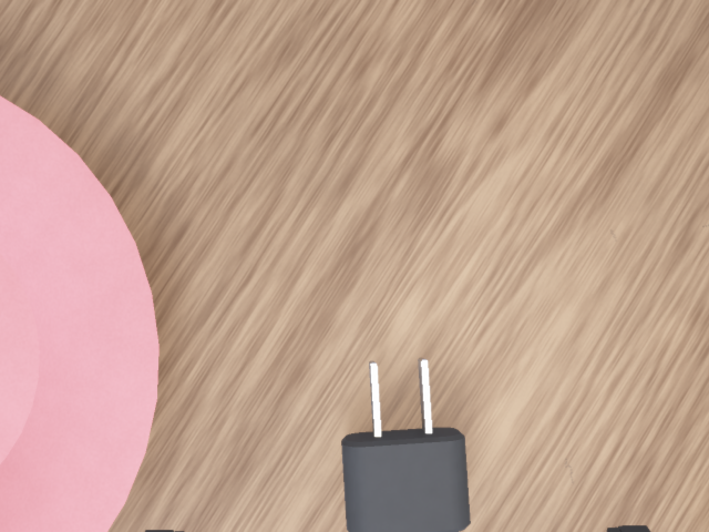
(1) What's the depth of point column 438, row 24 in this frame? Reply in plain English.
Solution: The depth at point column 438, row 24 is 206 mm.
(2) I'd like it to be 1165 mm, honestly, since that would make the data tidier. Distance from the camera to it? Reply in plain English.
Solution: The z-distance from the camera to point column 438, row 24 is 206 mm.
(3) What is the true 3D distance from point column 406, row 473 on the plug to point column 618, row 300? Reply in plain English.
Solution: The vector from point column 406, row 473 on the plug to point column 618, row 300 has a length of 74 mm.
